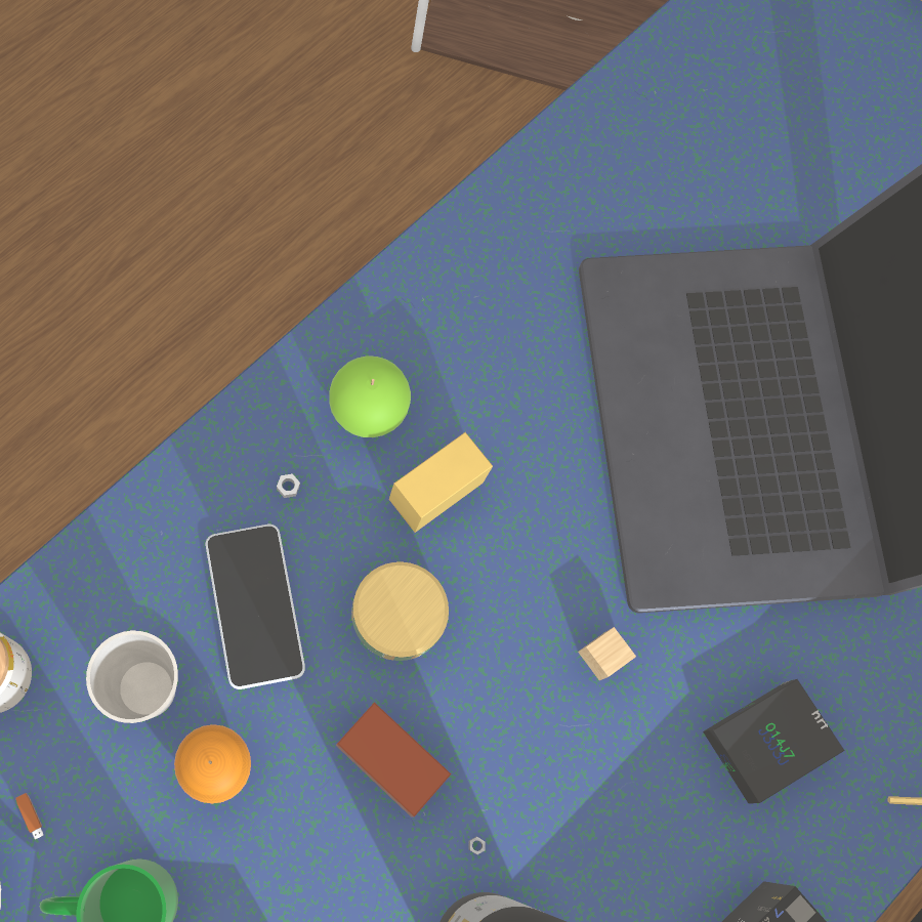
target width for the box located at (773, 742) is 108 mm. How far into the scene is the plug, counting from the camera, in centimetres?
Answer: 101.9 centimetres
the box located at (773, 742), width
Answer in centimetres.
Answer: 9.5 centimetres
